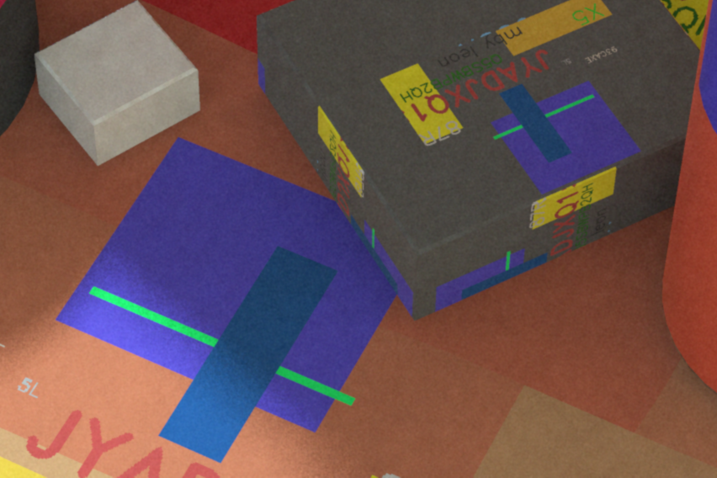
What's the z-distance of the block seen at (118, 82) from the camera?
0.663 metres
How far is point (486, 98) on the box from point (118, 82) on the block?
0.085 metres
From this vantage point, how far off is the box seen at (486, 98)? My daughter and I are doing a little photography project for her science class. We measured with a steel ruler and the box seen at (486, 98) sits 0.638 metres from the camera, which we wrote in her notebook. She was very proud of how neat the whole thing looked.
0.638 metres
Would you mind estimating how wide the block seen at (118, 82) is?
0.032 metres
